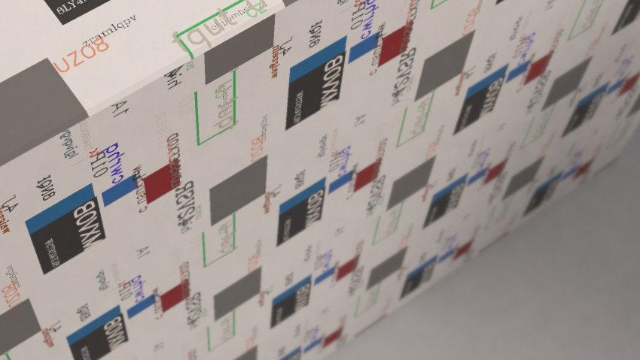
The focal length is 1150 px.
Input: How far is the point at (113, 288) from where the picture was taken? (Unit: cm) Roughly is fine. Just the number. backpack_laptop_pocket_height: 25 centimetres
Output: 23
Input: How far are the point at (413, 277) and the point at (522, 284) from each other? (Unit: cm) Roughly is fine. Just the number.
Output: 5
